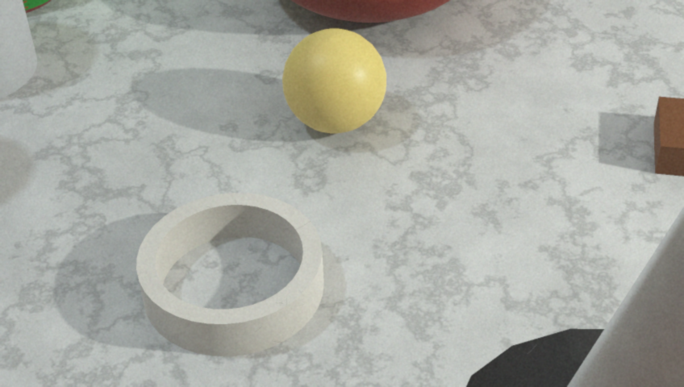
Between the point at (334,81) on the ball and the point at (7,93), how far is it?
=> About 8.9 inches.
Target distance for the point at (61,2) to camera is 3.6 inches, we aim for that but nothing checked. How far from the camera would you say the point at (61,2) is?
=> About 32.3 inches.
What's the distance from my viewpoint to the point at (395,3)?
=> About 28.7 inches.
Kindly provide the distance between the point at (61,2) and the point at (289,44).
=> About 6.9 inches.
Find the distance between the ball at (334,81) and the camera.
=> About 25.8 inches.
